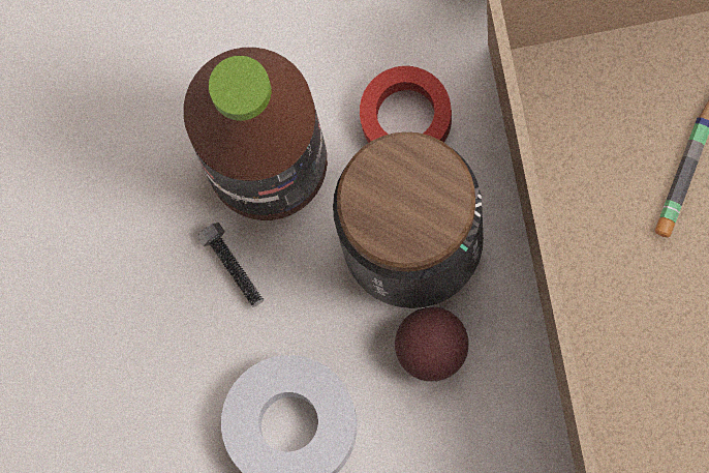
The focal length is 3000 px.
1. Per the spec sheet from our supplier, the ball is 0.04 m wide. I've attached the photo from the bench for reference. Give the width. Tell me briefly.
It's 0.04 m, as stated.
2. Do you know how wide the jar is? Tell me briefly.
0.08 m wide.
